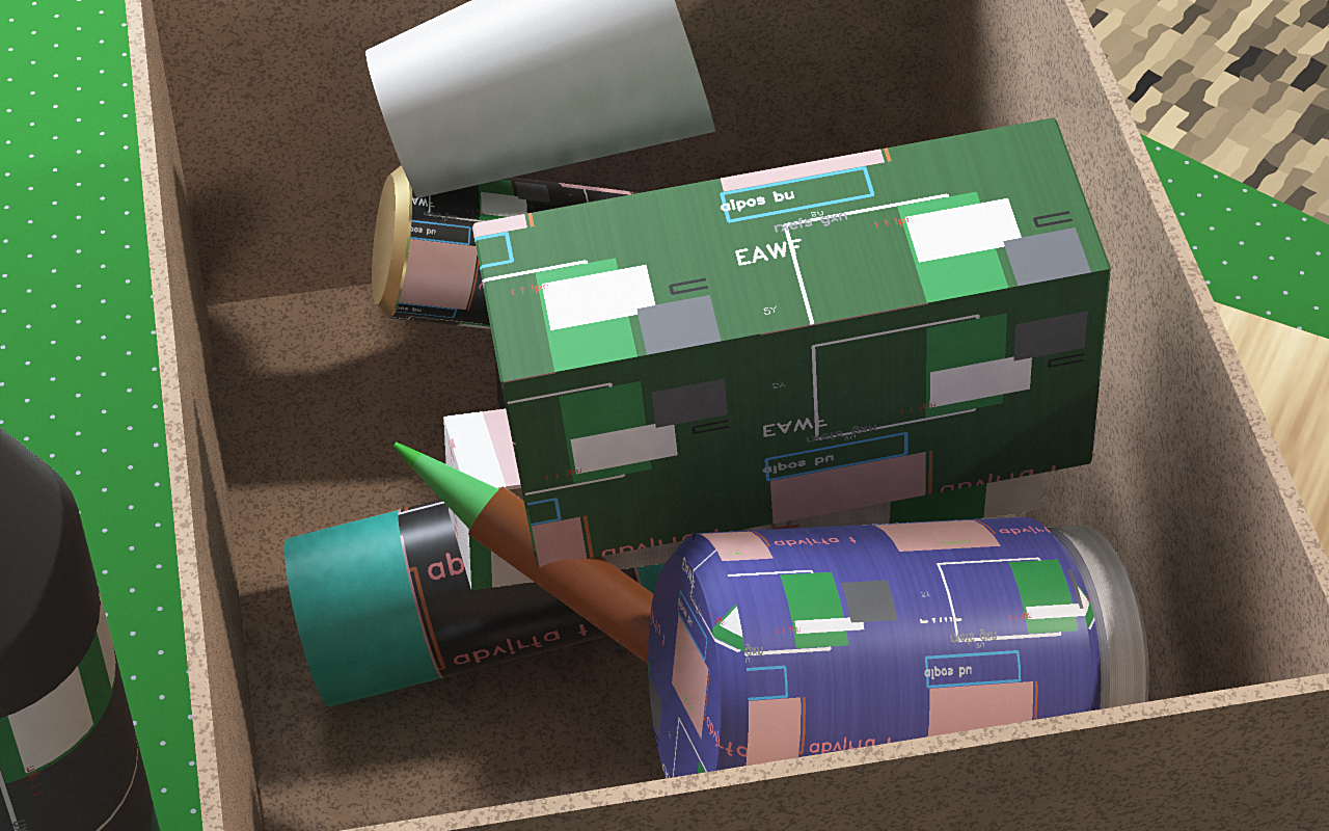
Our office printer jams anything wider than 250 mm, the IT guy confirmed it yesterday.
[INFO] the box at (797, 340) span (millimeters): 172
